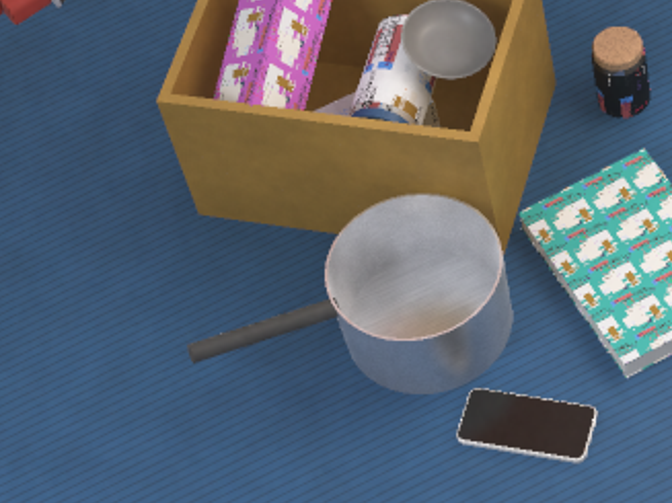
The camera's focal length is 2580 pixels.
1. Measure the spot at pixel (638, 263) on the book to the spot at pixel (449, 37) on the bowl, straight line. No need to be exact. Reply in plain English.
Straight-line distance, the spot at pixel (638, 263) on the book to the spot at pixel (449, 37) on the bowl: 0.3 m.
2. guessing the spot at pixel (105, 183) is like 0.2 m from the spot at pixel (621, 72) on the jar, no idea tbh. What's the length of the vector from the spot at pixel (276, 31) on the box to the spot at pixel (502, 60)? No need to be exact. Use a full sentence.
The distance from the spot at pixel (276, 31) on the box to the spot at pixel (502, 60) is 0.3 m.
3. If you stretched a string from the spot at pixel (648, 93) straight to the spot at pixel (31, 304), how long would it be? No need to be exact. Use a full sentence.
From the spot at pixel (648, 93) to the spot at pixel (31, 304) it is 0.8 m.
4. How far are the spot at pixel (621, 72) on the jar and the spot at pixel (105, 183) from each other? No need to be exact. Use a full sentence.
In the real scene, the spot at pixel (621, 72) on the jar and the spot at pixel (105, 183) are separated by 0.6 m, point to point.
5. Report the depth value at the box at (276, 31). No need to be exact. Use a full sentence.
The camera is separated from the box at (276, 31) by 2.9 m.
